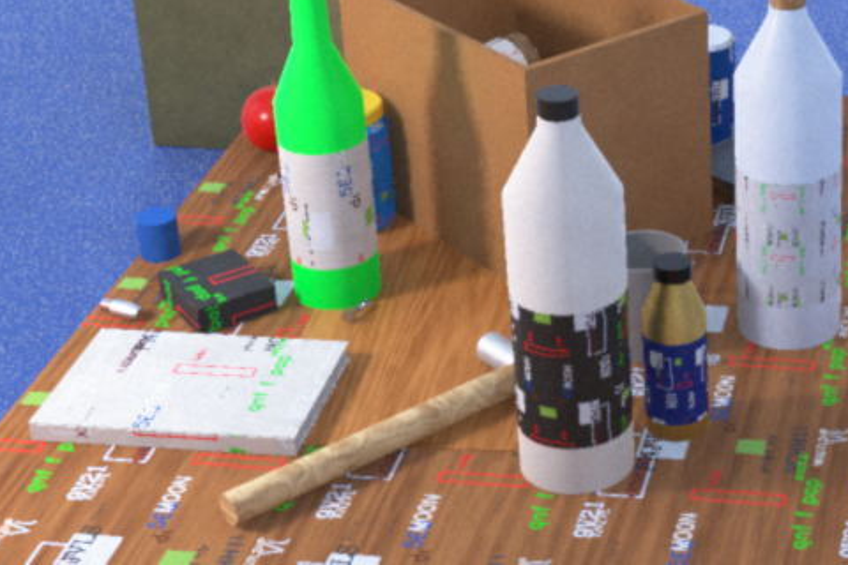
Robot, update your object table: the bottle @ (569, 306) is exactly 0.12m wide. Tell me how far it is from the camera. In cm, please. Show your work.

Physical size = 12.0 cm (your figure)
Endpoints: (508, 293), (626, 285)
Size in the image = √((626 - 508)² + (293 - 285)²) = 118 px
Focal length ≈ 2150 px
Depth = focal length · physical size / size in the image = 2150 · 12.0 / 118 = 218.6 cm
